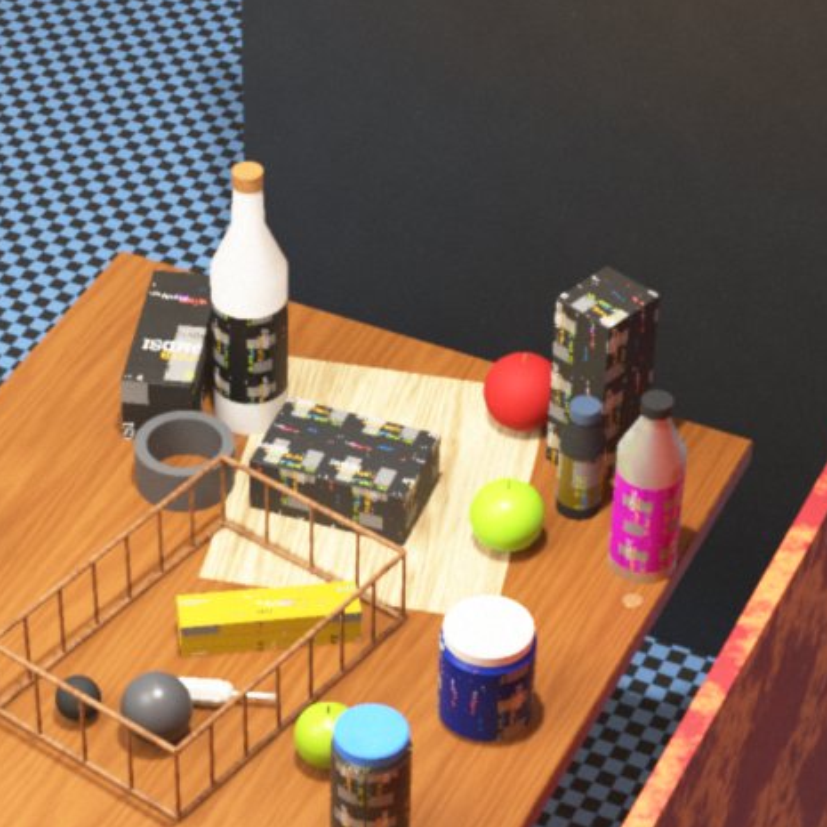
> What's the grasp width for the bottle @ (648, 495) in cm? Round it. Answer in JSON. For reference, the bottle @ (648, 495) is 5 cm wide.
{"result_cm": 5}
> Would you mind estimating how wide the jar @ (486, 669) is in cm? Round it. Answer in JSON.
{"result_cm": 7}
